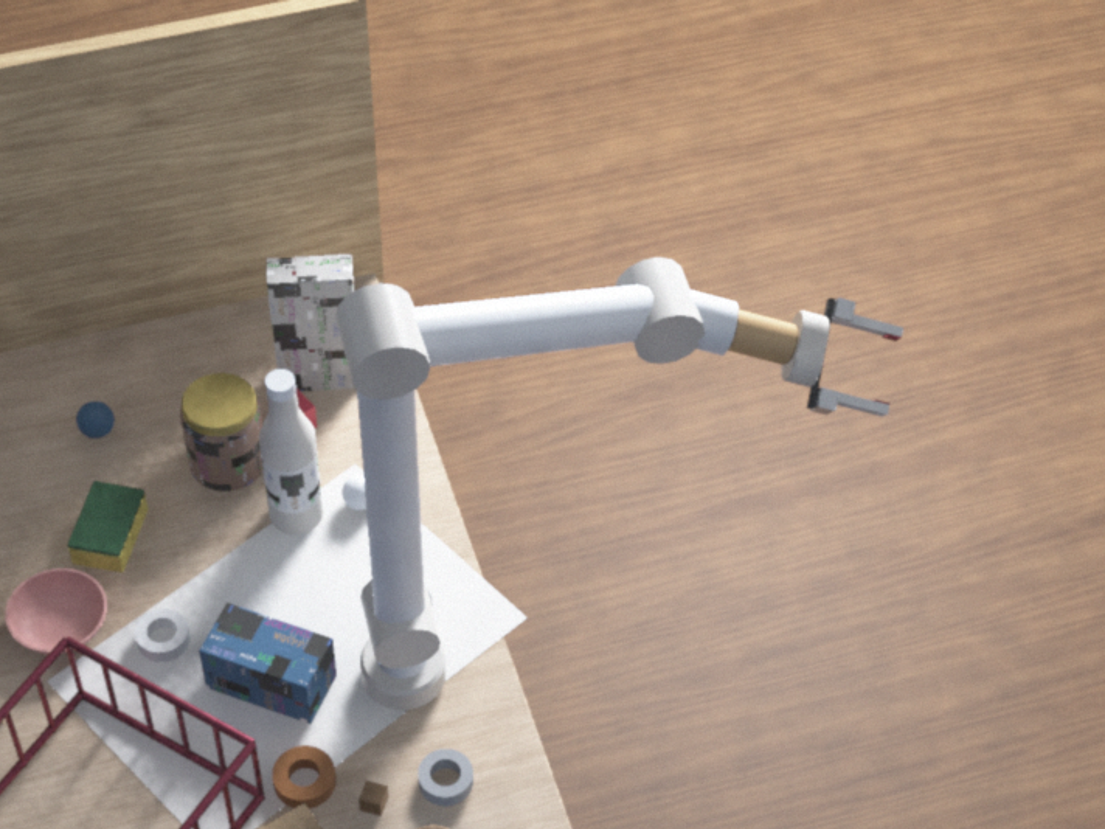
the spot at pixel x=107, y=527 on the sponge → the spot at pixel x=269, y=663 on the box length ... 28 cm
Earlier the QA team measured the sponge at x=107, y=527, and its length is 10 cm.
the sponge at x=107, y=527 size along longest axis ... 10 cm
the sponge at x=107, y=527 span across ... 7 cm
